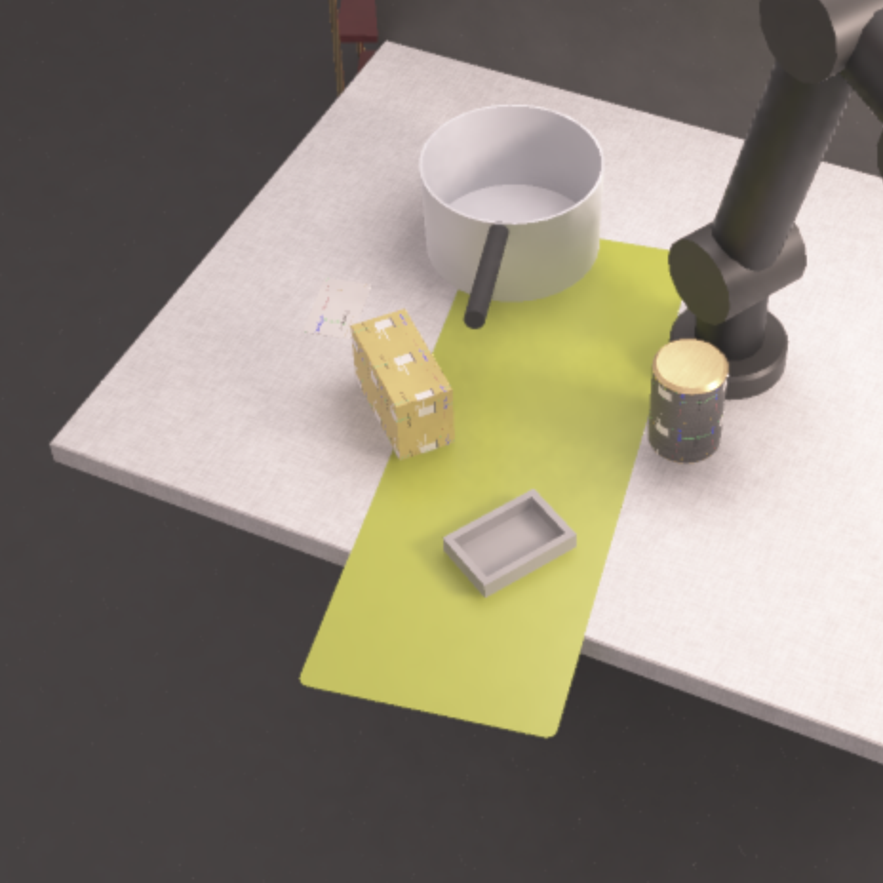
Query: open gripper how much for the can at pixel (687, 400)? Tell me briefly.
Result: Probably around 0.07 meters.
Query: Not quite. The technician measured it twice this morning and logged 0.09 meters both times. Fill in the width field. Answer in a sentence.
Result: It's 0.09 meters.
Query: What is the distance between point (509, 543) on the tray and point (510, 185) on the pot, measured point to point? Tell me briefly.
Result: Straight line: 0.66 meters.
